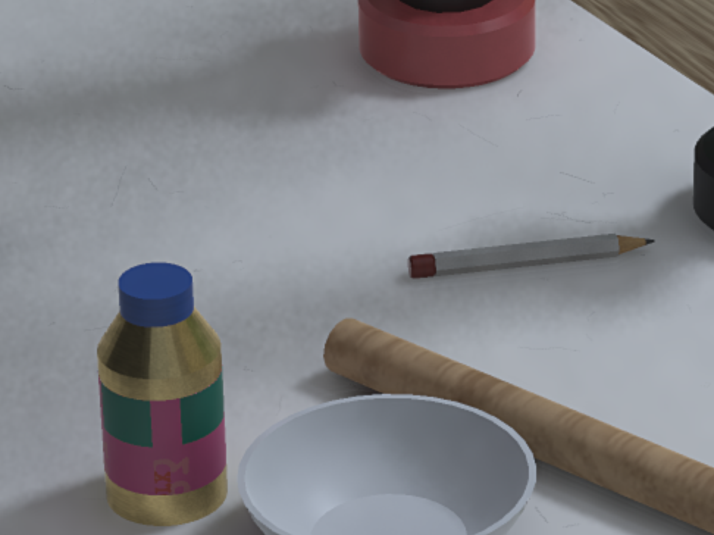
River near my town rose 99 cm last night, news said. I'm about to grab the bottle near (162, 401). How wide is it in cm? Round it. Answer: 5 cm.
